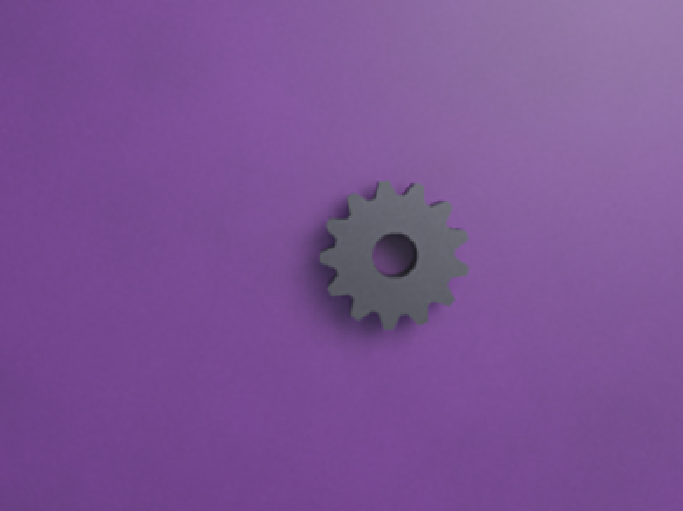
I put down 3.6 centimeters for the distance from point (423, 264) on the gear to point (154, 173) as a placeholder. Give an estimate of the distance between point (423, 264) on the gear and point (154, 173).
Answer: Around 5.8 centimeters, point to point.
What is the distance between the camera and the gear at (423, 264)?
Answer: About 16.8 centimeters from the camera.
